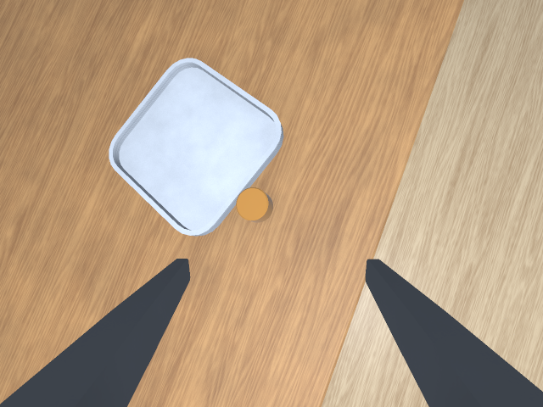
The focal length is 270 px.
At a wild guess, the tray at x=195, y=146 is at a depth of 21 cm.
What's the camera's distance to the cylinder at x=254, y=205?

24.7 cm

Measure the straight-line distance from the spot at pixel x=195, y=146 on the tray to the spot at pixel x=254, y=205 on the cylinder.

10.2 cm

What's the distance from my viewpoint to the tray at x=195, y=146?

29.2 cm

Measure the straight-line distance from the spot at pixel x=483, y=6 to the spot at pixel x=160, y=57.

151 cm

